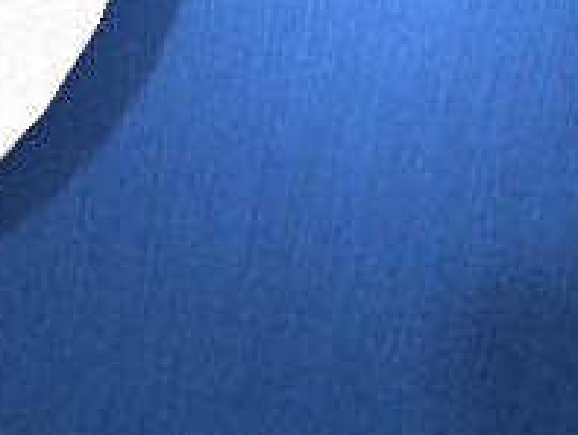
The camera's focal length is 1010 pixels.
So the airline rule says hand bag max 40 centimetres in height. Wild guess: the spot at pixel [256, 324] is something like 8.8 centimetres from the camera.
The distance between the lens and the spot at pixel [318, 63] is 14.6 centimetres.
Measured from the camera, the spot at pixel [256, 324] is 15.6 centimetres away.
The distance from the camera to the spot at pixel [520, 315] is 14.7 centimetres.
